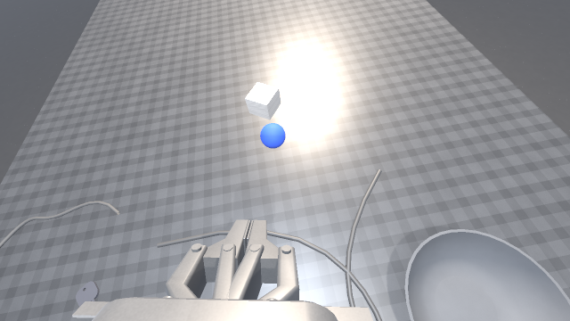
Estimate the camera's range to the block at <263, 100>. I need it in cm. 39.6 centimetres
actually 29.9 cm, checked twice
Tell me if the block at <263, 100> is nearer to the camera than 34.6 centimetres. yes
